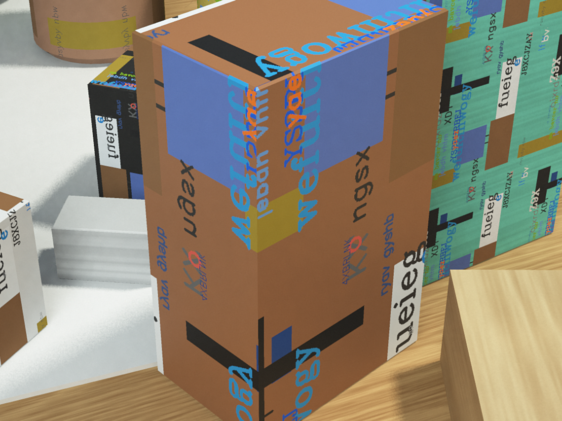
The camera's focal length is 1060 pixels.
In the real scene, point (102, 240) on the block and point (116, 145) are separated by 5.7 cm, point to point.
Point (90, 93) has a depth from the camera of 49.5 cm.
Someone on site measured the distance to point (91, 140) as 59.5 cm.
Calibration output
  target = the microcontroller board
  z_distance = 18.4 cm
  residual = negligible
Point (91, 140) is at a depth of 59.5 cm.
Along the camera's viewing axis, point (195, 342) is 40.3 cm out.
